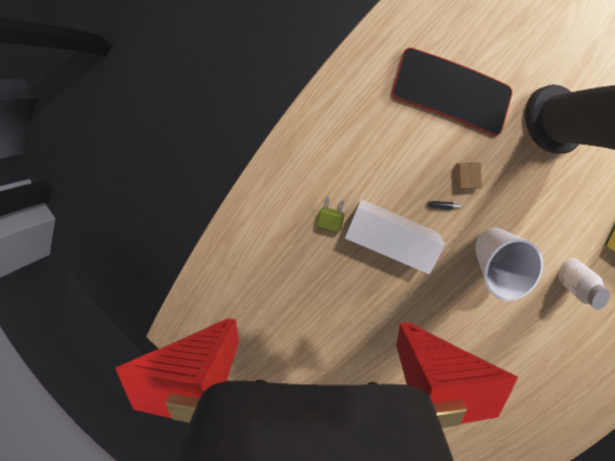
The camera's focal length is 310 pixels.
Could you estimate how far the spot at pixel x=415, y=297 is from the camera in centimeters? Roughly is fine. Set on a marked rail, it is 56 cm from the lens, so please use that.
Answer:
56 cm
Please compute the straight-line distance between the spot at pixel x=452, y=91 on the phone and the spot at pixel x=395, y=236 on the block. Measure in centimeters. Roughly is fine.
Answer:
26 cm
